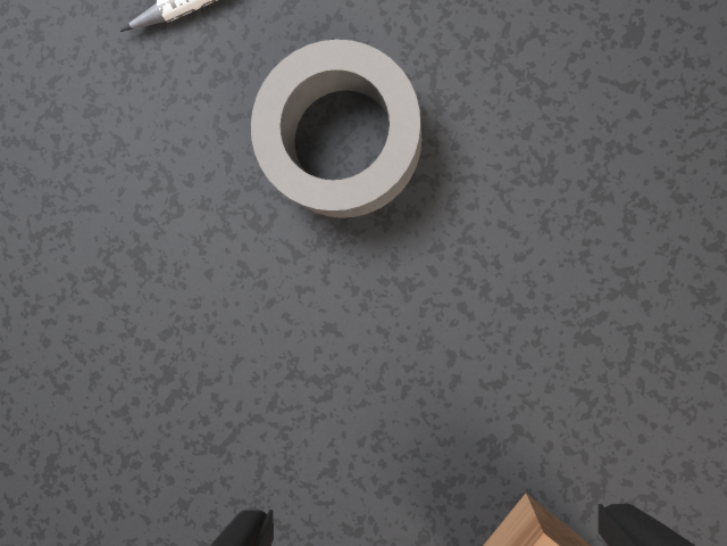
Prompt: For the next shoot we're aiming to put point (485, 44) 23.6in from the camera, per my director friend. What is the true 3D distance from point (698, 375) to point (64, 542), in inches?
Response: around 8.2in

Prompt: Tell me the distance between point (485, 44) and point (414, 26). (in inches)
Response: around 0.9in

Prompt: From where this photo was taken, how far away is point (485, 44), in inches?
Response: around 7.5in

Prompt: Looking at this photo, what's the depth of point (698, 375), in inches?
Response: around 7.1in

